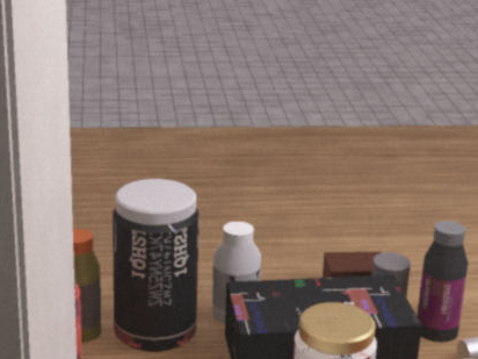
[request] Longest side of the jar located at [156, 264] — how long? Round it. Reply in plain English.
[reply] The overall length of the jar located at [156, 264] works out to 7 inches.
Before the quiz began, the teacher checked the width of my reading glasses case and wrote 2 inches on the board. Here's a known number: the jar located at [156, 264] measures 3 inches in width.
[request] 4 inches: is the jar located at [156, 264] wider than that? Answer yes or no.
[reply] no
